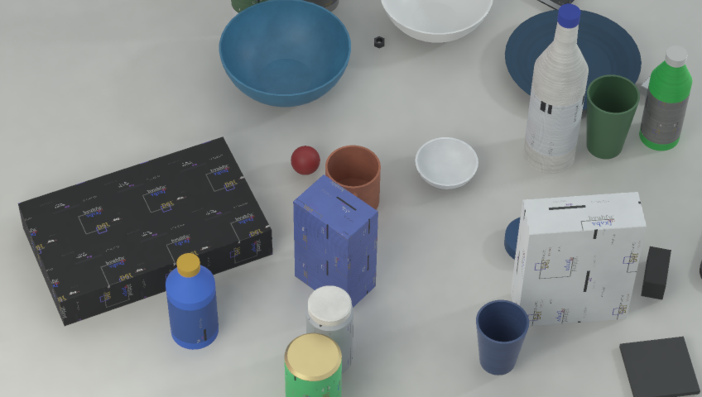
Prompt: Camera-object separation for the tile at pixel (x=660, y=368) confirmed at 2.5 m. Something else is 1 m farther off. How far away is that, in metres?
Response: That comes to 3.5 m.

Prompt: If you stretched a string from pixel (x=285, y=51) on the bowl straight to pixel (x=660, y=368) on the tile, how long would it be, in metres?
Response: Going straight from pixel (x=285, y=51) on the bowl to pixel (x=660, y=368) on the tile covers 0.76 m.

